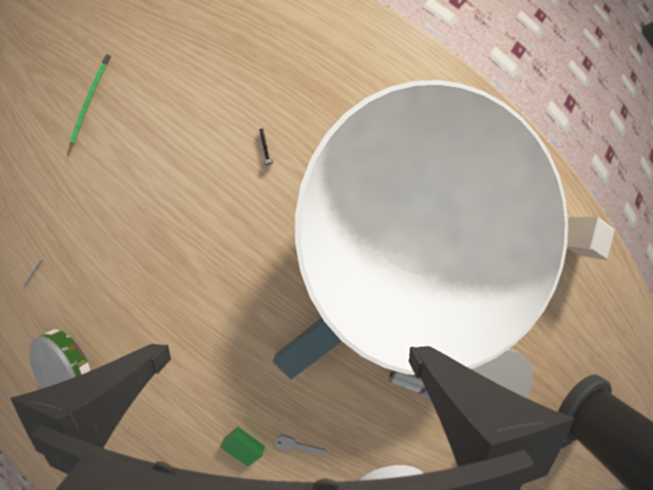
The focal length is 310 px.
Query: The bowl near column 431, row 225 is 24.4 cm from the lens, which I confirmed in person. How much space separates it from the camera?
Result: The camera is 24.4 cm from the bowl near column 431, row 225.
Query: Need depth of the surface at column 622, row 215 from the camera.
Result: 115.6 cm from the camera.
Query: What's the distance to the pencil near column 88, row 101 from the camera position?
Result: The camera is 23.2 cm from the pencil near column 88, row 101.
